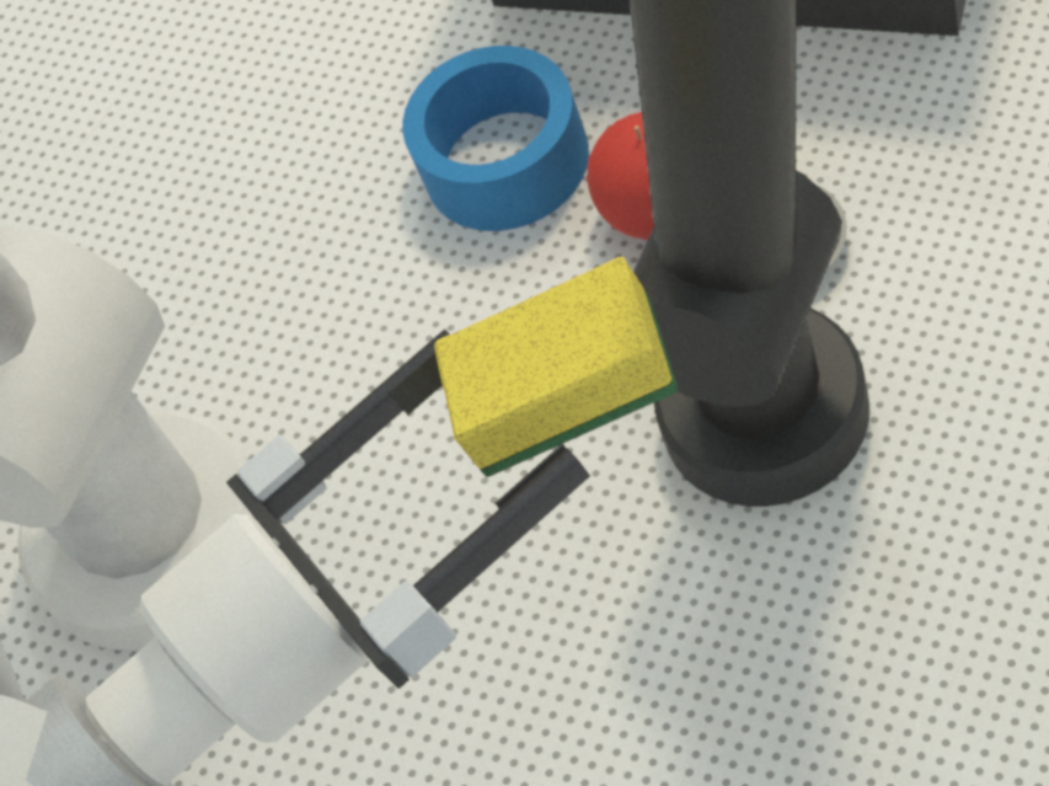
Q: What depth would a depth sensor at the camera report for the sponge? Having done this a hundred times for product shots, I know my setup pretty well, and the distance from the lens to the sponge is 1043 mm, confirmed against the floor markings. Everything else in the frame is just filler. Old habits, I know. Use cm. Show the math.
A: Distance = 104.3 cm (given)
Answer: 104.3 cm
